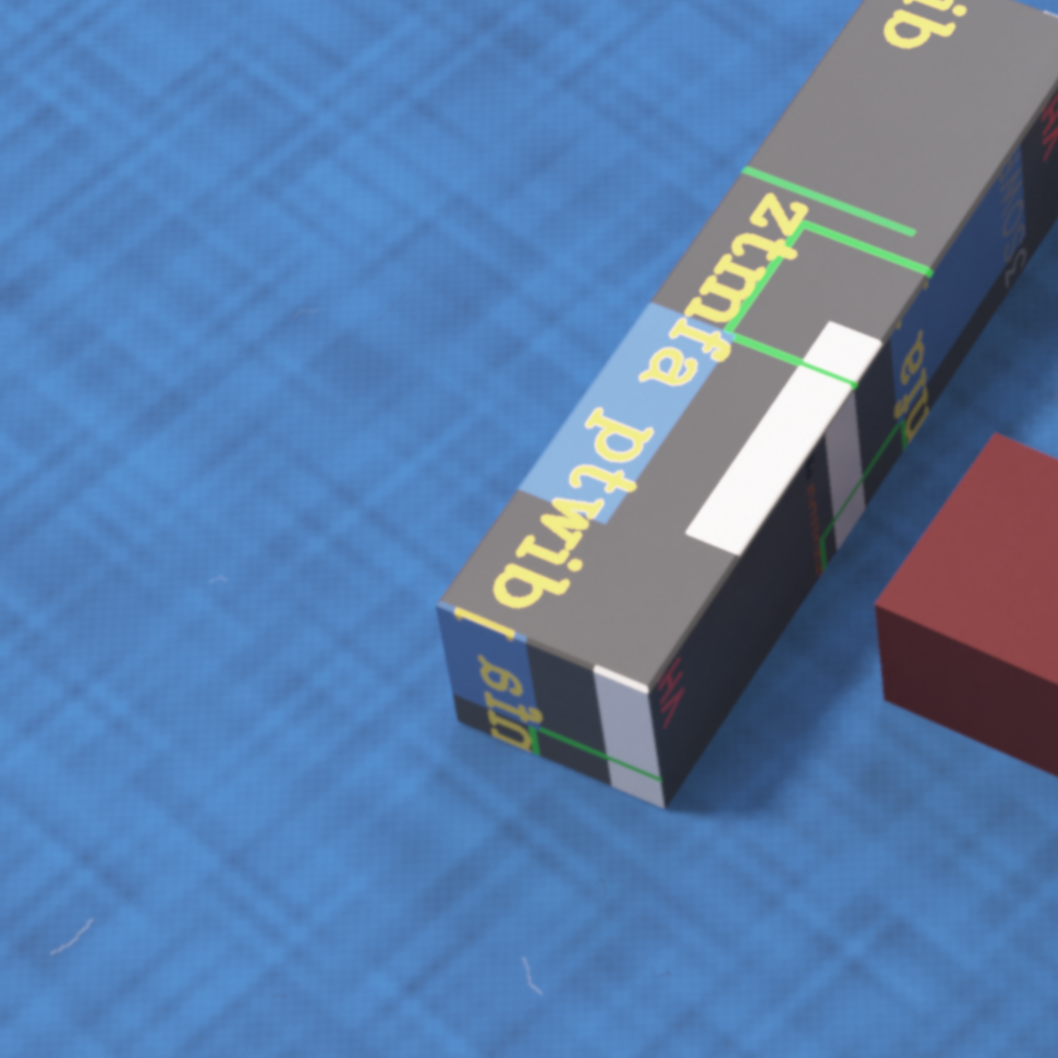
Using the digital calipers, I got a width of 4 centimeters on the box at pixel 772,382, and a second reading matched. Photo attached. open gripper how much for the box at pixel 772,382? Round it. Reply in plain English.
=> No need to estimate: it's 4 centimeters.
